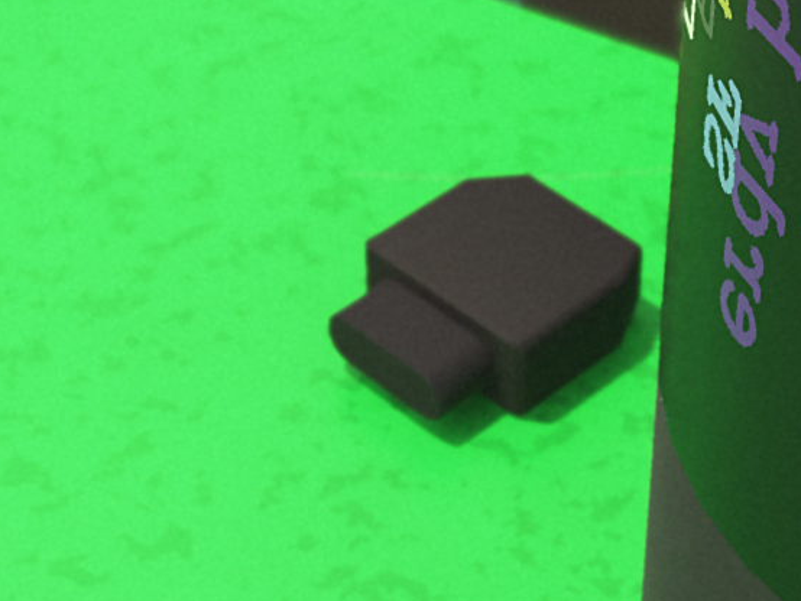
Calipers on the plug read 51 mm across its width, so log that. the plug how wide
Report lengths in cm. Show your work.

True size ≈ 5.1 cm (given)
So the width is 5.1 cm.
